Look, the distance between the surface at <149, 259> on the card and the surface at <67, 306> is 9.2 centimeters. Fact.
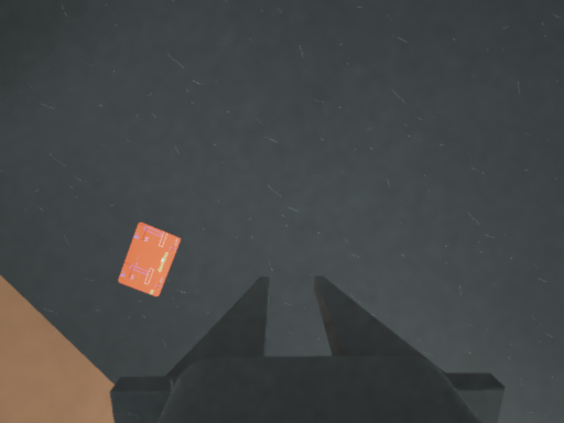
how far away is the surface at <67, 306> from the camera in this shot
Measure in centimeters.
23.1cm.
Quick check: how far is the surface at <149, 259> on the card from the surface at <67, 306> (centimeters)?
9.2cm.
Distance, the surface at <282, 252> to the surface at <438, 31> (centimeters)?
22.1cm.
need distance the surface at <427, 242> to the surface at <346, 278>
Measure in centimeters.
8.1cm.
